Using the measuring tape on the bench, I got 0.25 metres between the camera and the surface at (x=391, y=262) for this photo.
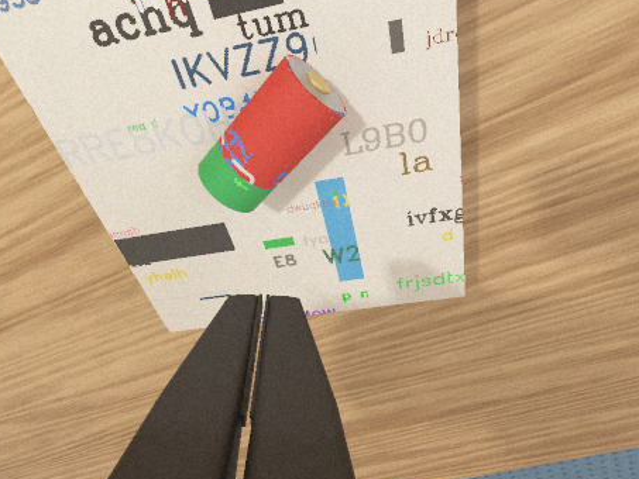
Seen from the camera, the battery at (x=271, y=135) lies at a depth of 0.175 metres.
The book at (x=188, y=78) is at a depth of 0.195 metres.
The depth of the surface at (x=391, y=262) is 0.25 metres.
